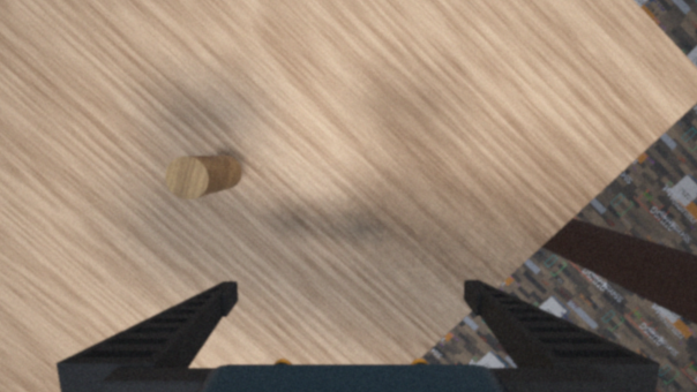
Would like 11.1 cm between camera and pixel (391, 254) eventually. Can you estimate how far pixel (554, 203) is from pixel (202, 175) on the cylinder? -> Around 26.8 cm.
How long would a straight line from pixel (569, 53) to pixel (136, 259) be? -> About 39.1 cm, straight-line.
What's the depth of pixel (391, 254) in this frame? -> Depth: 27.2 cm.
